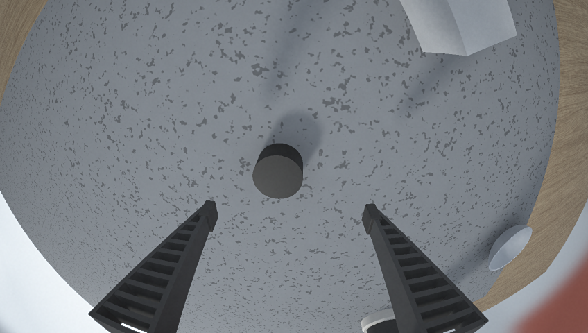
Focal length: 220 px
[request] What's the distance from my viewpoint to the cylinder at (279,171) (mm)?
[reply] roughly 162mm
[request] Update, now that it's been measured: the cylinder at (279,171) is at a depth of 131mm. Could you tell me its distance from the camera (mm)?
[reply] 131mm
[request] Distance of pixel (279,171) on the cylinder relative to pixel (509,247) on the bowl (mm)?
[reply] roughly 331mm
